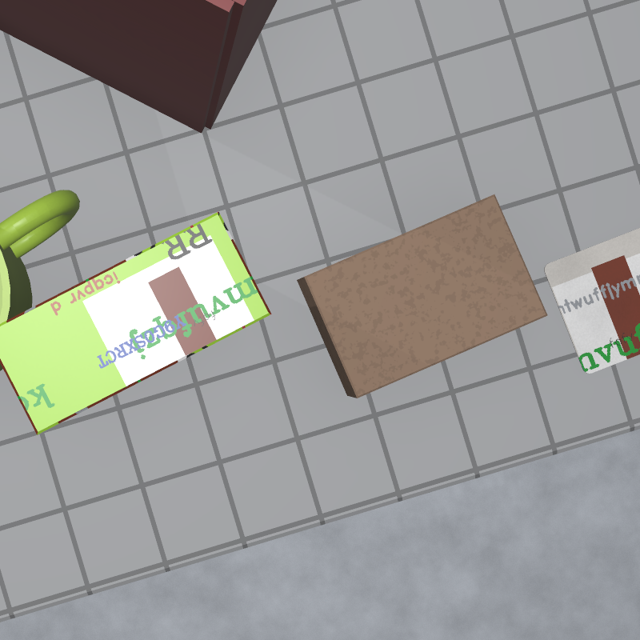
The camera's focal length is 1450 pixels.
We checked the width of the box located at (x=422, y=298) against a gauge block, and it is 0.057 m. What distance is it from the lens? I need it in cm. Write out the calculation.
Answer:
True size ~ 5.7 cm (given)
Endpoints: (395, 236), (448, 357)
Size in pixels = sqrt((448 - 395)**2 + (357 - 236)**2) = 132 px
Depth = focal length * true size / size in pixels = 1450 * 5.7 / 132 = 62.6 cm
